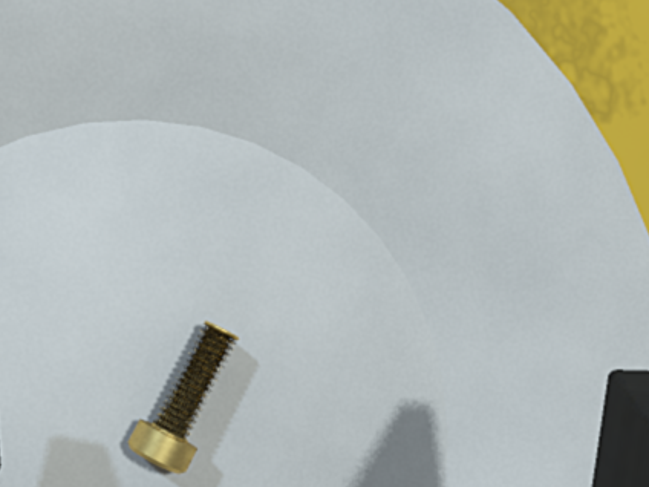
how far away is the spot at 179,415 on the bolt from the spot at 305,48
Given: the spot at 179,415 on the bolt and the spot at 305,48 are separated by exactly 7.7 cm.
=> 7.7 cm
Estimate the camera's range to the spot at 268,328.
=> 17.2 cm
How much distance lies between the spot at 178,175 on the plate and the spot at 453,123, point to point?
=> 6 cm
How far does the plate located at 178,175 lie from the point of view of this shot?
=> 16.5 cm
